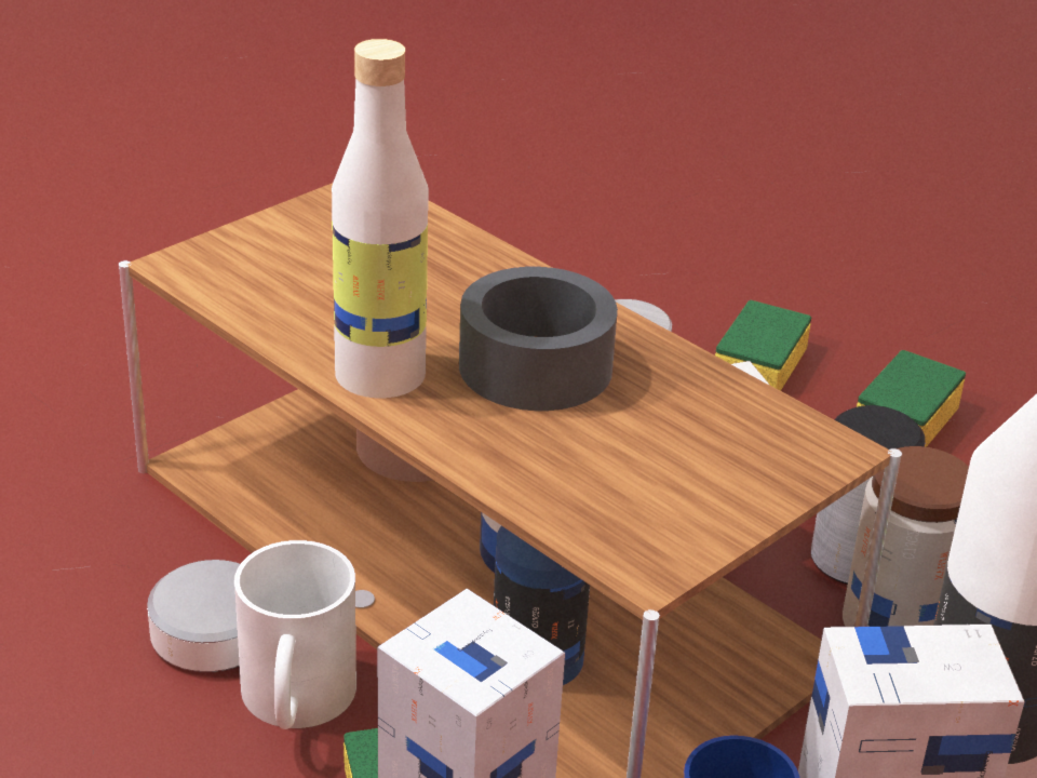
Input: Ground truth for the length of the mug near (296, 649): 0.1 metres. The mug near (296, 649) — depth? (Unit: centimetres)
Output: Around 94.3 cm
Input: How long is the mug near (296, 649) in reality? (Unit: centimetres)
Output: 10 cm
